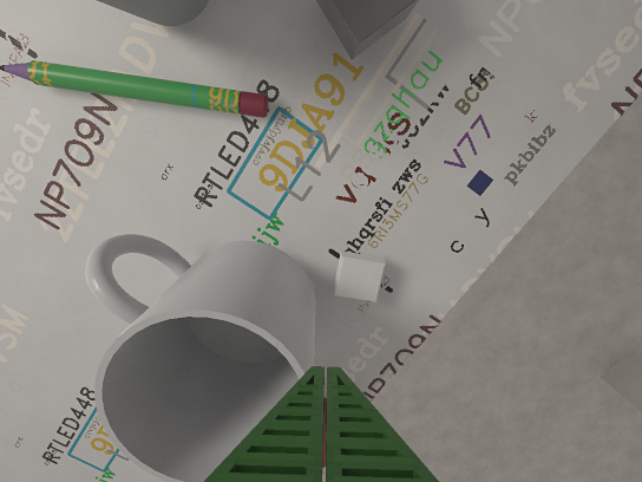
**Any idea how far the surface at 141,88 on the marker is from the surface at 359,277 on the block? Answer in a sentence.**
The direct distance between the surface at 141,88 on the marker and the surface at 359,277 on the block works out to 15.8 centimeters.

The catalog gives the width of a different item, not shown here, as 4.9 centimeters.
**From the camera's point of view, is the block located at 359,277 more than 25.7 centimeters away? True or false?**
false

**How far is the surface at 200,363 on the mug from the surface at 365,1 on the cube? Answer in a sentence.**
Measured point to point, the surface at 200,363 on the mug and the surface at 365,1 on the cube are 21.6 centimeters apart.

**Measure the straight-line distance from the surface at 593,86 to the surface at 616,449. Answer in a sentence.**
As the crow flies, the surface at 593,86 to the surface at 616,449 is 159.4 centimeters.

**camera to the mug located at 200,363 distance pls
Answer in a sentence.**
The z-distance from the camera to the mug located at 200,363 is 22.6 centimeters.

